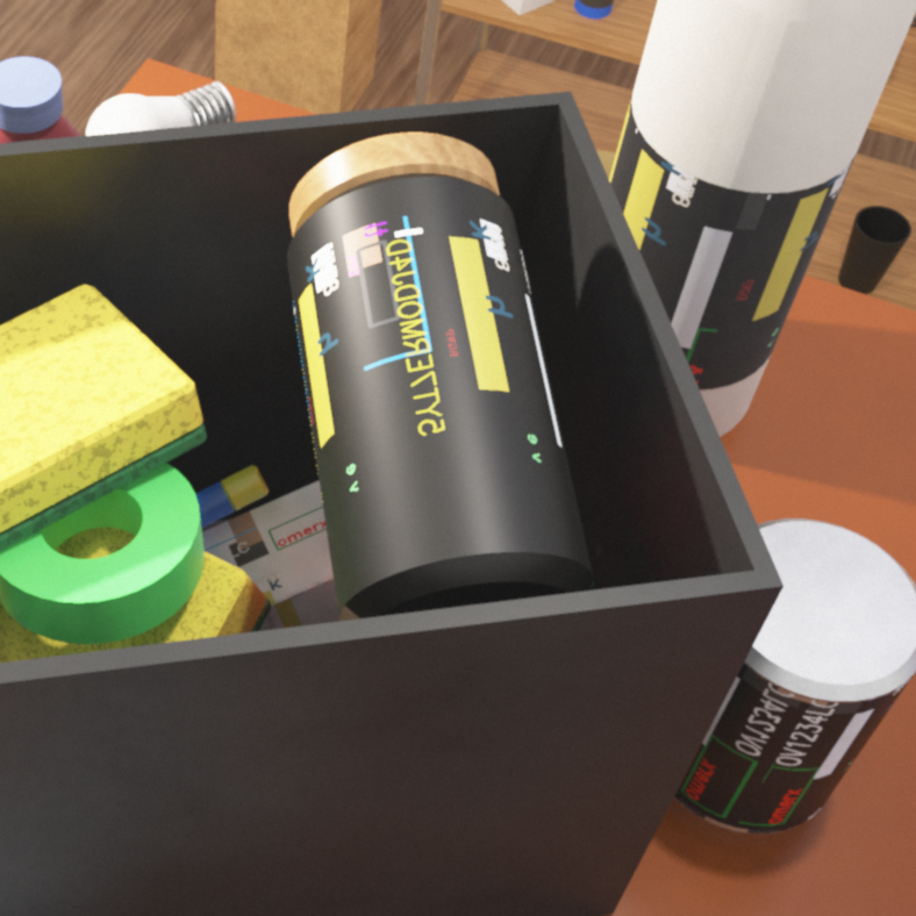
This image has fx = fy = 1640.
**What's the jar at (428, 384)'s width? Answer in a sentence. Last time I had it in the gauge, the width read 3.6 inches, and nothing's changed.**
The width across the jar at (428, 384) works out to 3.6 inches.

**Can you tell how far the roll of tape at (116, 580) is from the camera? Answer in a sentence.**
Seen from the camera, the roll of tape at (116, 580) lies at a depth of 25.2 inches.

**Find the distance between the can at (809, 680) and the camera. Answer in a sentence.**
The depth at the can at (809, 680) is 27.8 inches.

